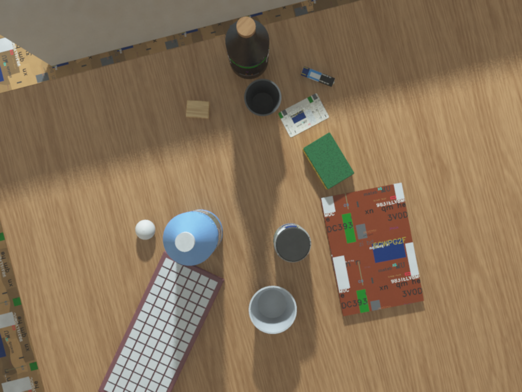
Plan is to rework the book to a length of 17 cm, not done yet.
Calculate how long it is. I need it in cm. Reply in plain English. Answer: The longest visible dimension of the book is 23 cm.
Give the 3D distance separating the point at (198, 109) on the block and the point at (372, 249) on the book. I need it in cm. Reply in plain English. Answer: The distance from the point at (198, 109) on the block to the point at (372, 249) on the book is 43 cm.
